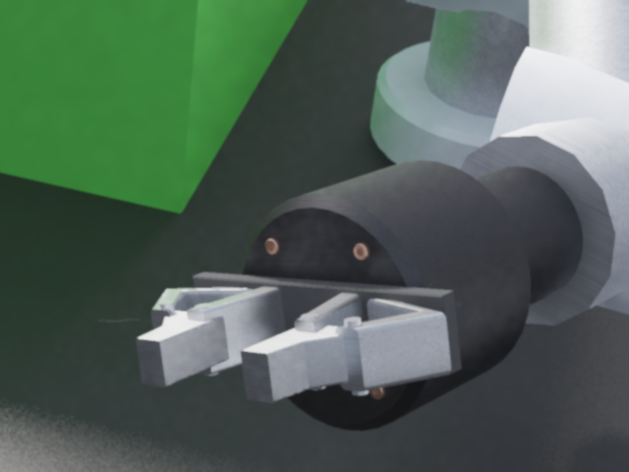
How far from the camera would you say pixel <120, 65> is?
69.8 centimetres from the camera.
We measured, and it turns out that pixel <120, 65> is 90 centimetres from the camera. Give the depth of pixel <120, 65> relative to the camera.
The answer is 90 centimetres.
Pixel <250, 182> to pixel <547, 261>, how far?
Straight line: 36.8 centimetres.
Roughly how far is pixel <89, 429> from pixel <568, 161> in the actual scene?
It comes to 28 centimetres.
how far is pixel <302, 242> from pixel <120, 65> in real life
It comes to 35.2 centimetres.
